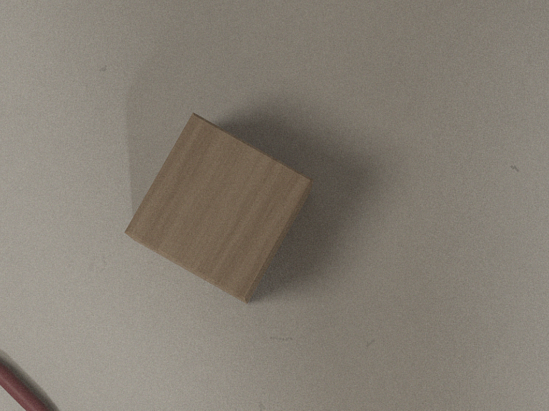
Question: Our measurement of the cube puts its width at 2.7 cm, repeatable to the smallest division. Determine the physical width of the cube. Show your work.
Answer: Actual span ≈ 2.7 cm (from the question)
Answer: 2.7 cm
